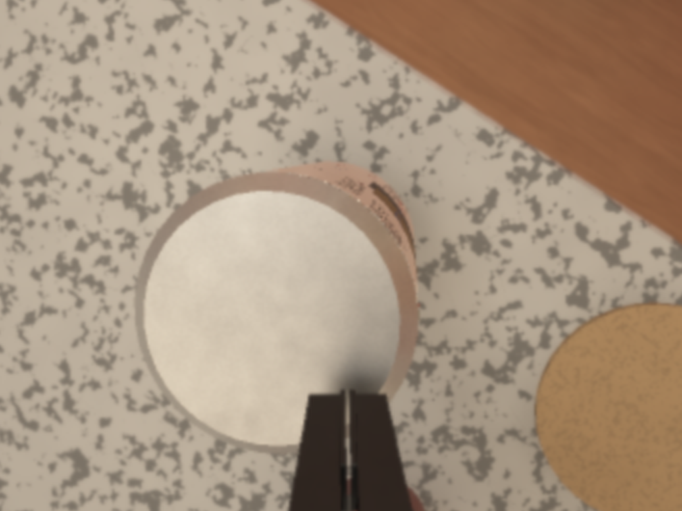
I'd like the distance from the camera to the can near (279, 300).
0.147 metres.
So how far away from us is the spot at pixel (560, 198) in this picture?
Around 0.256 metres.
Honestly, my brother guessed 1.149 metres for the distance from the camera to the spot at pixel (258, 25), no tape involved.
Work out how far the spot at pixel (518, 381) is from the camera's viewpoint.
0.269 metres from the camera.
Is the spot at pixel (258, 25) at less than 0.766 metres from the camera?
yes
